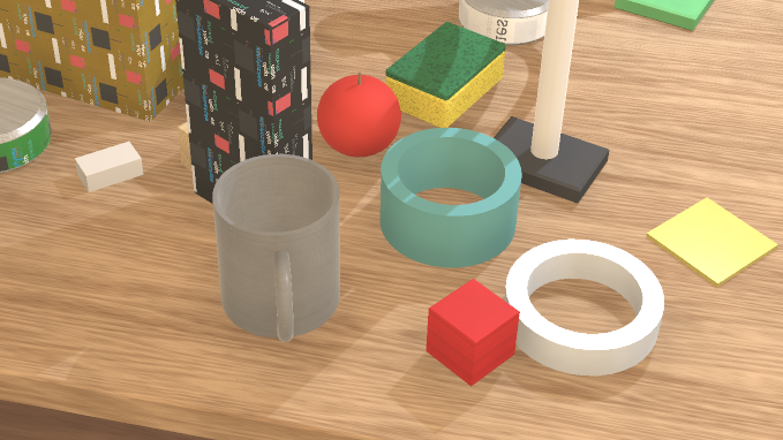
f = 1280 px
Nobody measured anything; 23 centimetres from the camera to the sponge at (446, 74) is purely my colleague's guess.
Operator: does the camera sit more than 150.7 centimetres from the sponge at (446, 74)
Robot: No
